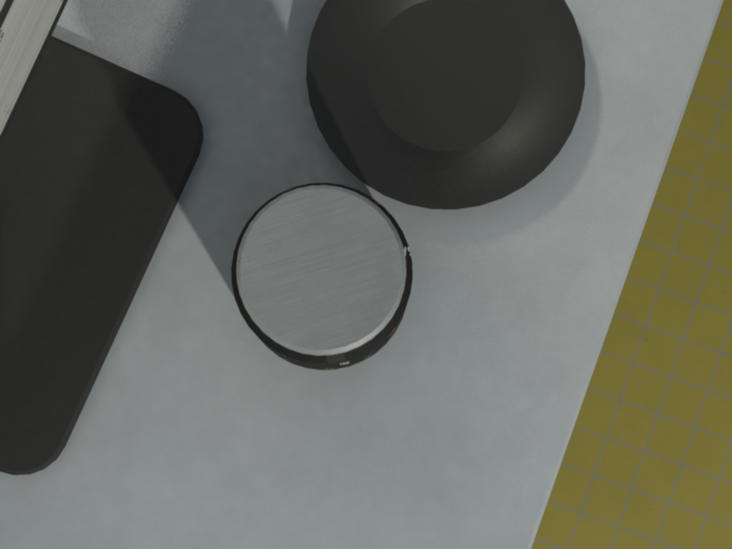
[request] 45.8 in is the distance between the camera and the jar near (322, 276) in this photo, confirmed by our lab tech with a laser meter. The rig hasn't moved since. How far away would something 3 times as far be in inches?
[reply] That comes to 137.4 in.
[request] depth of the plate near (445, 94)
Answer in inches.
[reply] 51.3 in.
